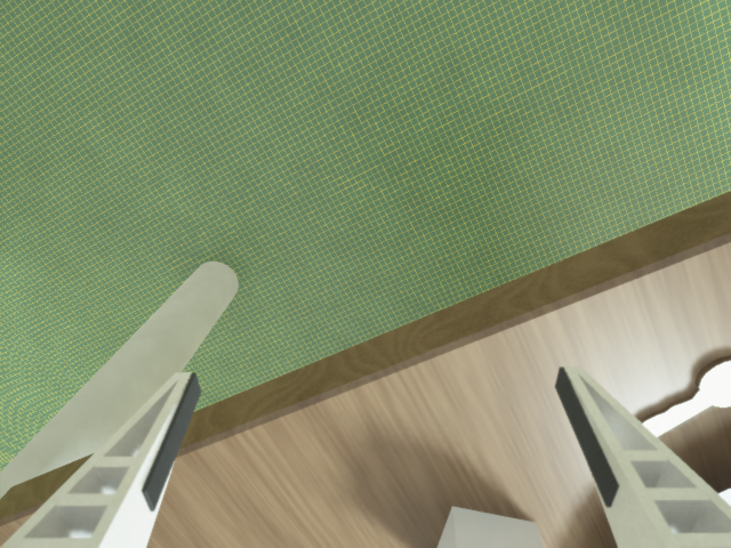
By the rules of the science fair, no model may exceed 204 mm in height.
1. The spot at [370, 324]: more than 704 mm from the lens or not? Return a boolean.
true
